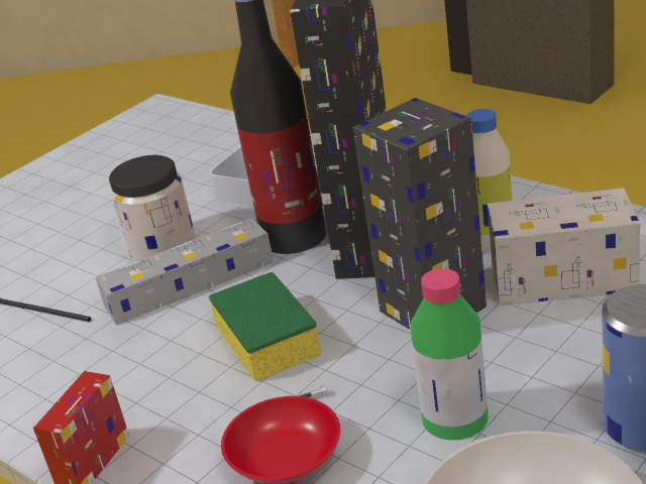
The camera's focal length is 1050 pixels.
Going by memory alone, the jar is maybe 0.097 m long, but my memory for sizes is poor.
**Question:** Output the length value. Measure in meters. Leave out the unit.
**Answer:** 0.11

